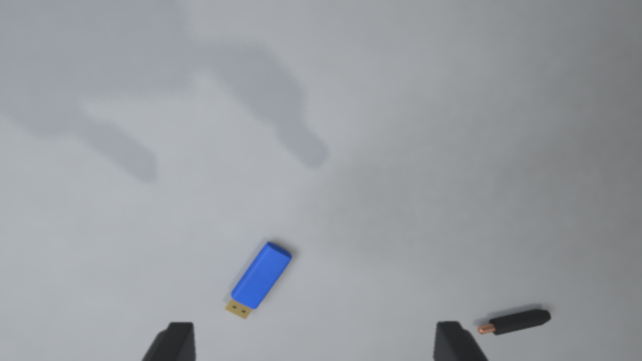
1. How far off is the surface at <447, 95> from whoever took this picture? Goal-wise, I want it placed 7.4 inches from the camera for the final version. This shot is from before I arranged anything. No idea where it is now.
8.4 inches.
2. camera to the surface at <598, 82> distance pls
9 inches.
